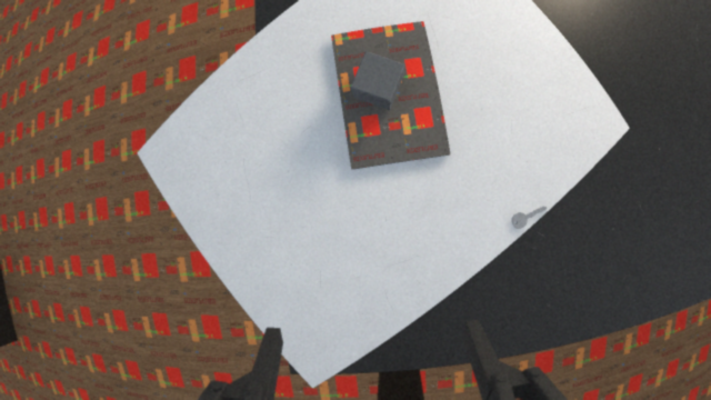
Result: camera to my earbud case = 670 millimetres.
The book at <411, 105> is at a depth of 410 millimetres.
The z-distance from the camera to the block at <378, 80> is 367 millimetres.
